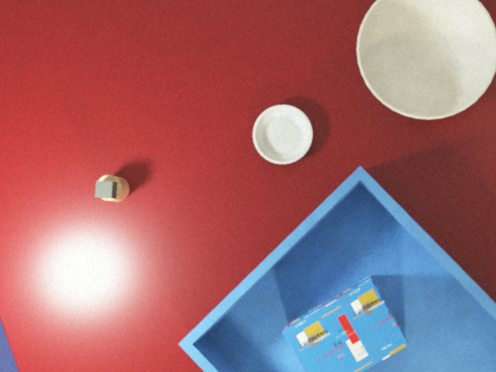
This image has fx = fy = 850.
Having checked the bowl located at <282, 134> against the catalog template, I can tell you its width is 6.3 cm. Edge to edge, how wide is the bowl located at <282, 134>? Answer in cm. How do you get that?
True size = 6.3 cm (from the question)
So the width is 6.3 cm.
